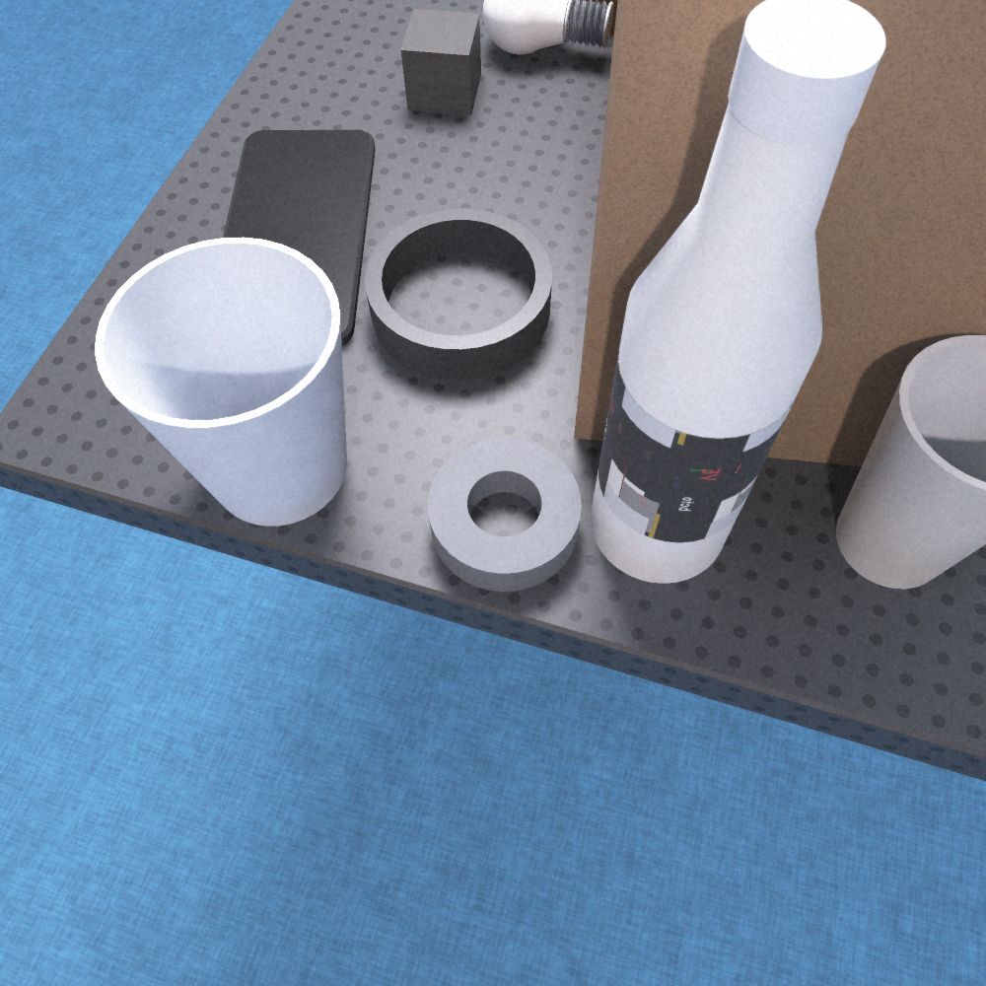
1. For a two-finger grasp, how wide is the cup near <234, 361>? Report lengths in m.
My estimate is 0.112 m.
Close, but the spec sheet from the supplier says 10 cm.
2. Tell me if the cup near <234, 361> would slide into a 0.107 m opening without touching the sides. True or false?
True.
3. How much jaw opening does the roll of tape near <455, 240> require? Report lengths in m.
0.08 m
